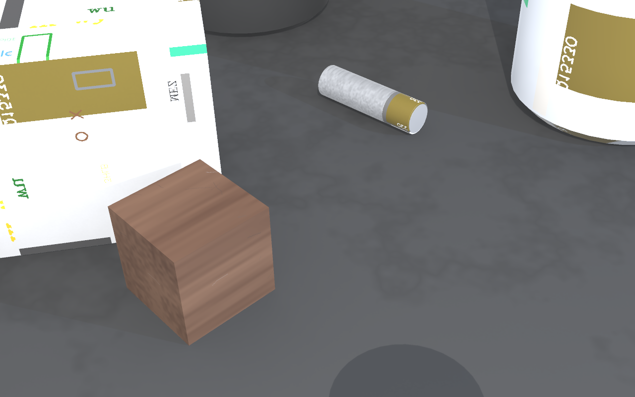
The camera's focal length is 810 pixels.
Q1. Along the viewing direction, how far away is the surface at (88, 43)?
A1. Approx. 25.1 centimeters.

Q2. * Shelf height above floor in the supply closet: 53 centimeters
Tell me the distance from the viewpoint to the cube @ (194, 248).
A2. Approx. 23.8 centimeters.

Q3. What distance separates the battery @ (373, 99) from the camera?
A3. Approx. 34.5 centimeters.

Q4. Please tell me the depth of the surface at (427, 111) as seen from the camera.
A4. Approx. 34.5 centimeters.

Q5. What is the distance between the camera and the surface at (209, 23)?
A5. Approx. 41 centimeters.

